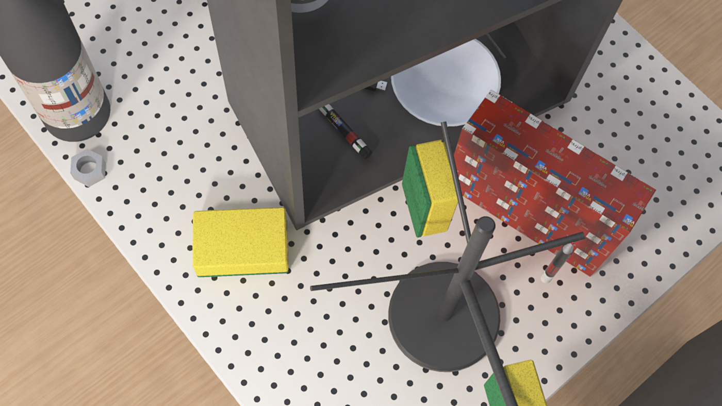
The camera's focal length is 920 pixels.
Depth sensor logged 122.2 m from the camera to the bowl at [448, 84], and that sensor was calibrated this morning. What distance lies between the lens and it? I think there's been a mix-up: it looks like 122.2 centimeters, not 122.2 m.
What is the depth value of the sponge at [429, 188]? 89.7 centimeters
